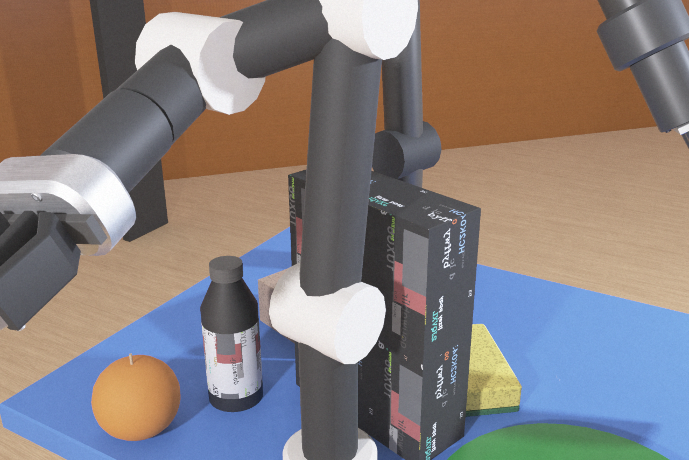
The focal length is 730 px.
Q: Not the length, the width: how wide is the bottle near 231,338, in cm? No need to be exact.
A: ~5 cm
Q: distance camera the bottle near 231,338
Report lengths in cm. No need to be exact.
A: ~66 cm
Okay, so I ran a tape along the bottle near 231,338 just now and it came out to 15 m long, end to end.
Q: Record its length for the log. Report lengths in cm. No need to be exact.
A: About 15 cm, going by the photo. Is 15 m a typo?
